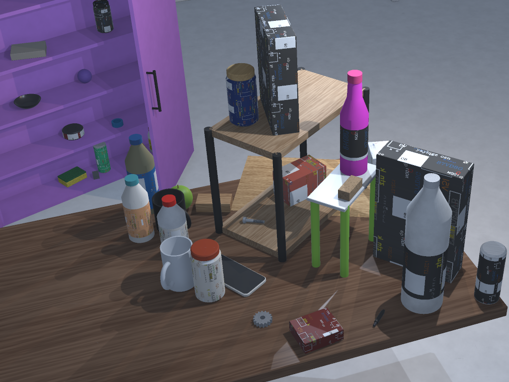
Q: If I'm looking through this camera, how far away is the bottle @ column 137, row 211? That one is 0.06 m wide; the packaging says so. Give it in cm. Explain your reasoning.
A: Real size ≈ 6.0 cm (from the question)
Opposite edges: (124, 210), (149, 206)
Size in pixels = √((149 - 124)² + (210 - 206)²) = 25 px
Focal length ≈ 790 px
Distance from the camera = focal length × real size / size in pixels = 790 × 6.0 / 25 = 189.6 cm
